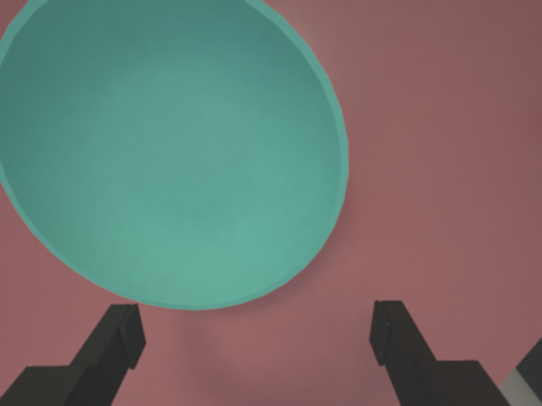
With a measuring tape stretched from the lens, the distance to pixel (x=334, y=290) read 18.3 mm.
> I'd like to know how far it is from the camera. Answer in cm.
18.3 mm can't be right. It looks like about 18.3 centimetres.
